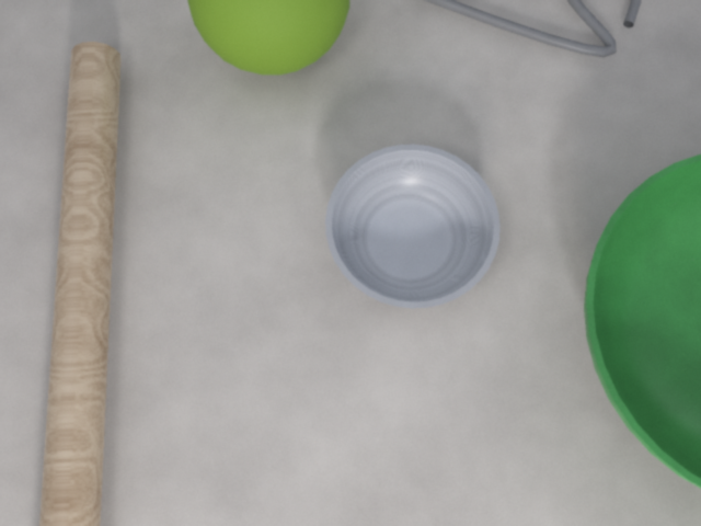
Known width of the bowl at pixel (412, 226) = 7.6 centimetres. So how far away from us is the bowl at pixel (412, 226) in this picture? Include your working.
Real size = 7.6 cm (your figure)
Edges: (325, 226), (500, 226)
Apparent size = 500 - 325 = 175 px
Focal length ≈ 760 px
Distance from the camera = focal length × real size / apparent size = 760 × 7.6 / 175 = 33.0 cm
